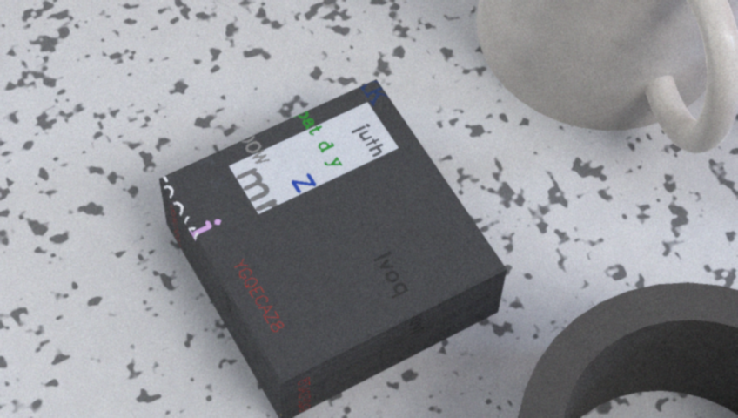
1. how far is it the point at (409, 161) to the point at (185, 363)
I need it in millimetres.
91mm
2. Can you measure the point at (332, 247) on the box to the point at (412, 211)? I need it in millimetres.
27mm
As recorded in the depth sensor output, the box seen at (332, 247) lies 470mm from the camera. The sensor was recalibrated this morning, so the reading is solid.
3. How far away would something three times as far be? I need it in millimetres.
1410mm
